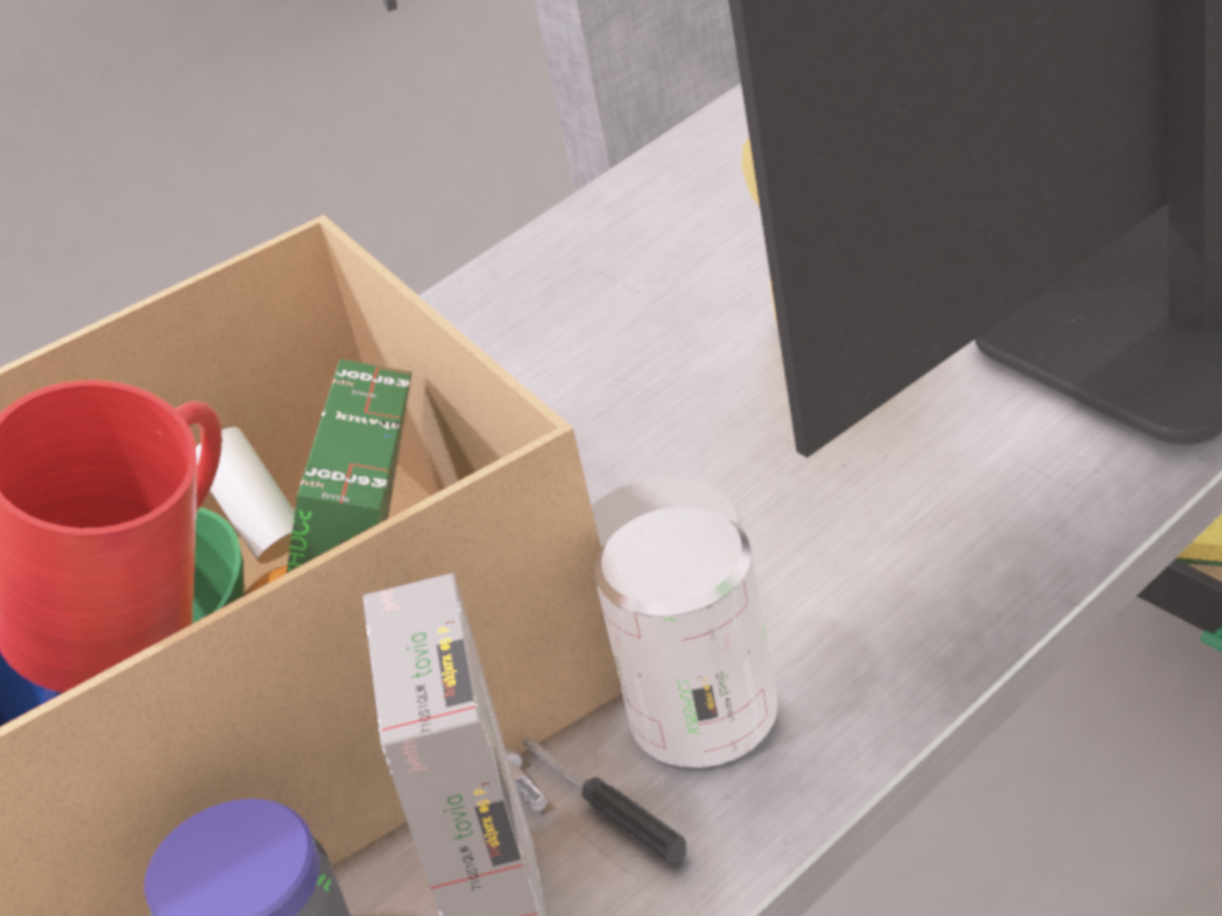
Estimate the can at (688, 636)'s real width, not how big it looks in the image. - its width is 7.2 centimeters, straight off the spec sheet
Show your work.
Actual size = 7.2 cm, as given
There's nothing to calculate: the width is 7.2 cm.
